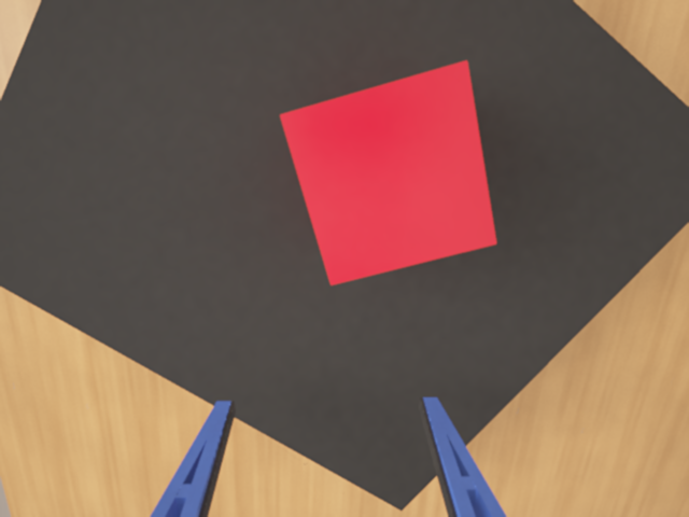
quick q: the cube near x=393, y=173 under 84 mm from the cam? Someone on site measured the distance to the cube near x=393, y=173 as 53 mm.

Yes.

